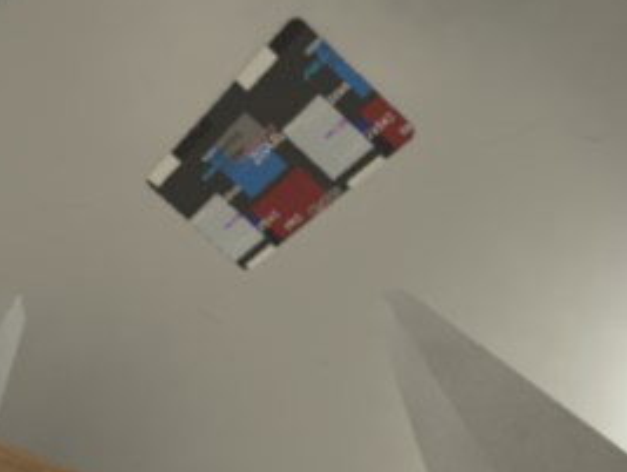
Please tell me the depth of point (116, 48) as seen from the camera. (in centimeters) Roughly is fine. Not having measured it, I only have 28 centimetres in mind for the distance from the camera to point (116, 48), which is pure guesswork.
22
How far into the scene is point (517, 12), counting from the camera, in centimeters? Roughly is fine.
20
